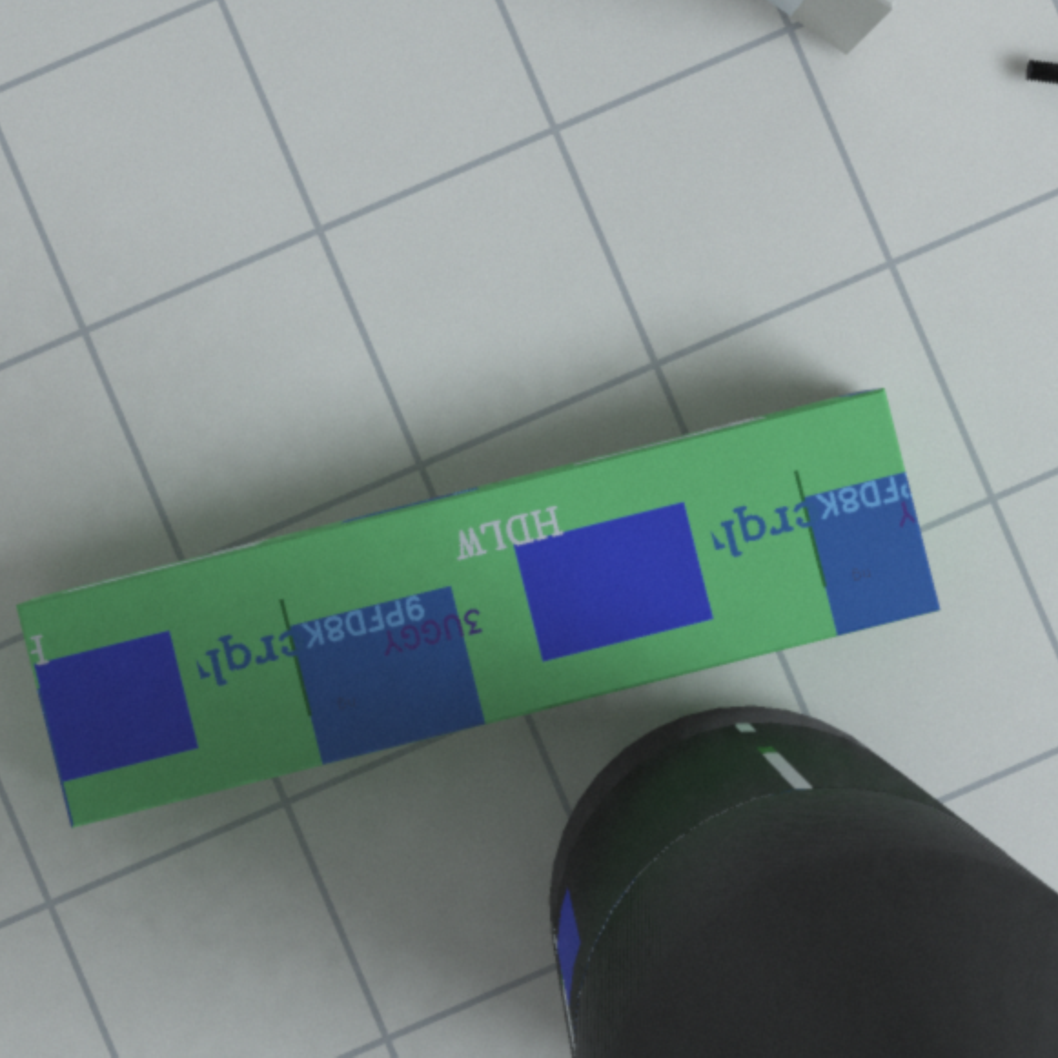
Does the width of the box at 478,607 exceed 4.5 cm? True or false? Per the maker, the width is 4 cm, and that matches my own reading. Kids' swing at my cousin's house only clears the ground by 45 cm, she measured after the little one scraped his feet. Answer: False
